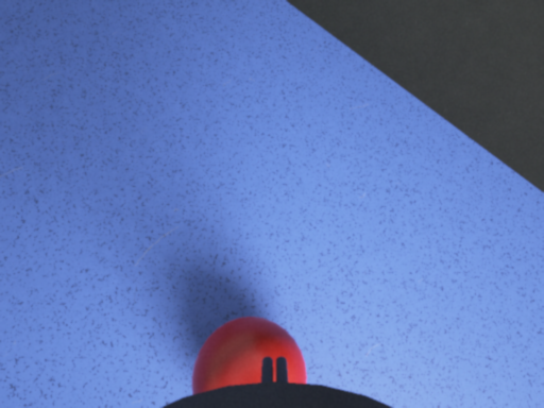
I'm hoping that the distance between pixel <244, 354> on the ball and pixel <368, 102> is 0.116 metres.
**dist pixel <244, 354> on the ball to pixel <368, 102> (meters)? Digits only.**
0.152

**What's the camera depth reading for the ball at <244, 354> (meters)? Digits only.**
0.109

